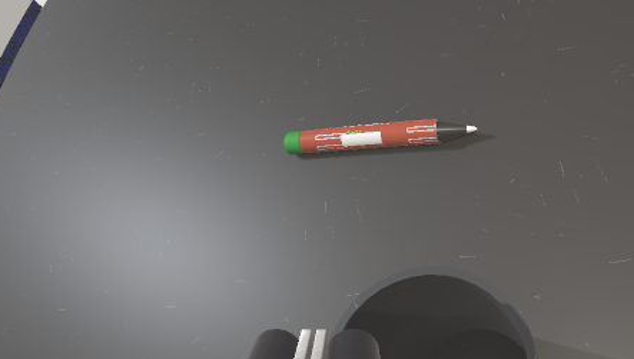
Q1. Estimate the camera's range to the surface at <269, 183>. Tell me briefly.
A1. Approximately 0.355 m.

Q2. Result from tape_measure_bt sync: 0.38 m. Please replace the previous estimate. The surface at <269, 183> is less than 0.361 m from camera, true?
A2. no

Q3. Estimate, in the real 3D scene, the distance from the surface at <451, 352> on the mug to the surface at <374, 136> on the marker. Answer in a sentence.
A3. It comes to 0.158 m.

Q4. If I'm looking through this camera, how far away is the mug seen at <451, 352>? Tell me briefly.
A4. 0.253 m.

